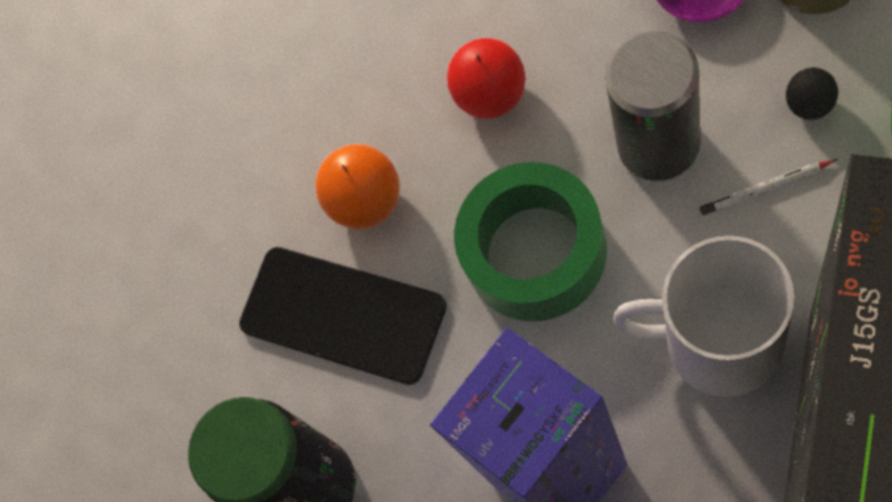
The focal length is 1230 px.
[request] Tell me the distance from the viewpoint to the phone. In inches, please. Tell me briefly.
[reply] In camera coordinates, the phone has a depth of 38.7 inches.
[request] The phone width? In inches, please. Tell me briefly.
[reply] The true width of the phone is 3 inches.
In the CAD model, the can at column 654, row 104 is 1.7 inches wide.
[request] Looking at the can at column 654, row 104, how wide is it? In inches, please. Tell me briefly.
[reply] Width-wise, the can at column 654, row 104 comes in at 1.7 inches.
